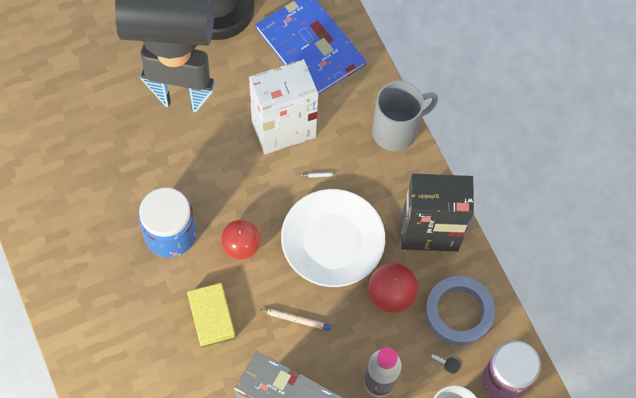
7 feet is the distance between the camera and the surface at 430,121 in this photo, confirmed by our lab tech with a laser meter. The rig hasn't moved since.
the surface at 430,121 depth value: 7 feet
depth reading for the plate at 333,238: 5 feet
